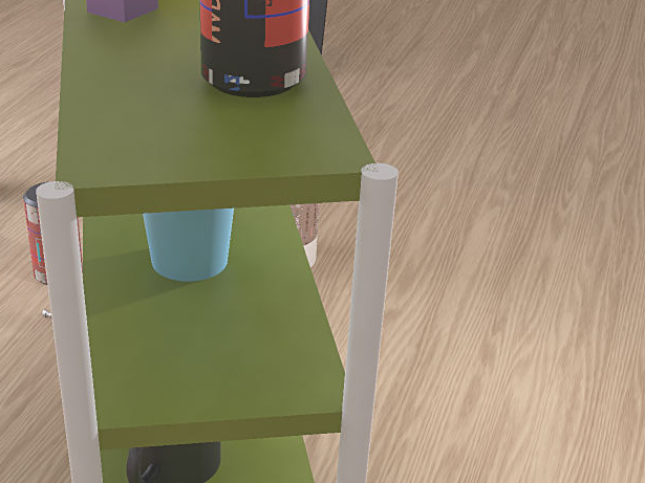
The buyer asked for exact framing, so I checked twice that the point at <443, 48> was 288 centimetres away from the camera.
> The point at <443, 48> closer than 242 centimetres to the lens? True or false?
false
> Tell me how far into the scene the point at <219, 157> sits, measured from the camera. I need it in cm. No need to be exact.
about 75 centimetres
